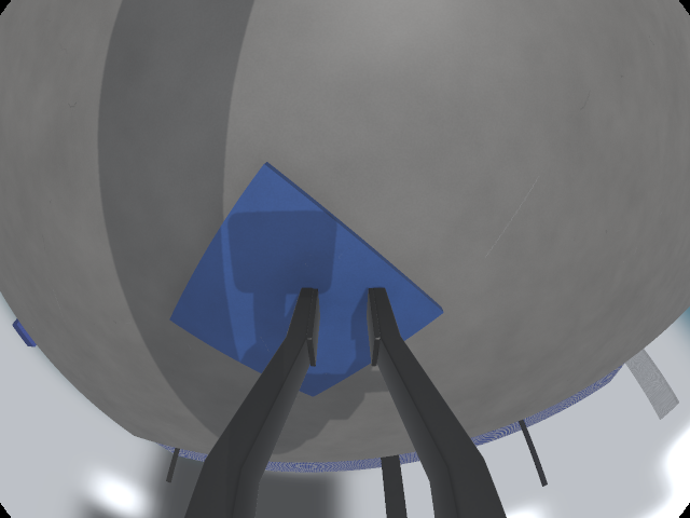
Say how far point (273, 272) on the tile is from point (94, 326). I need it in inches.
7.3 inches
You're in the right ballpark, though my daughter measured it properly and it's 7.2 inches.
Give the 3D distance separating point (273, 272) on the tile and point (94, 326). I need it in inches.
7.2 inches
